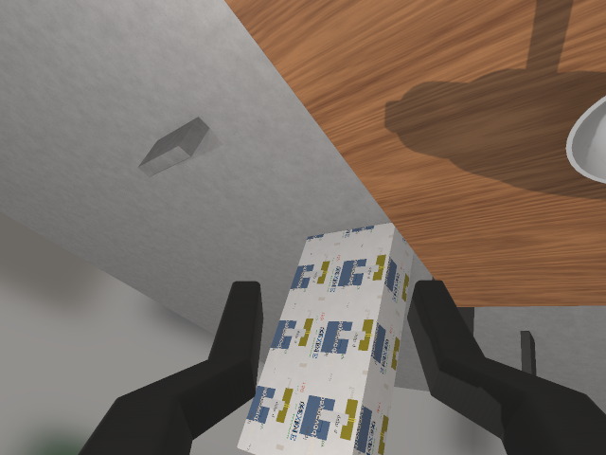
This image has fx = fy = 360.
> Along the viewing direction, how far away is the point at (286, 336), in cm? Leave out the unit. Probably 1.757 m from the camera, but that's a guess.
189.9
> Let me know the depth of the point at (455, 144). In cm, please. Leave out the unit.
27.8
